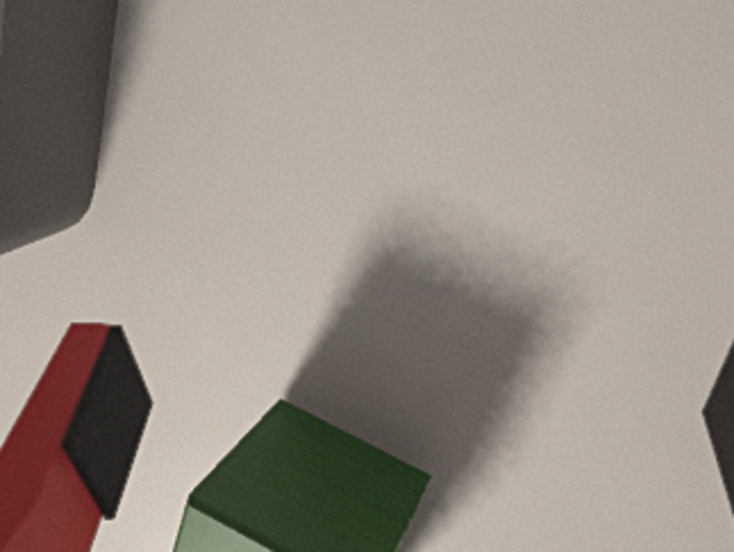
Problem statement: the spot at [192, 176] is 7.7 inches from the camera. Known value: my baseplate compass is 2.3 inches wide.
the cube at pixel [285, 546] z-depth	6.5 inches
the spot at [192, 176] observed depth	7.7 inches
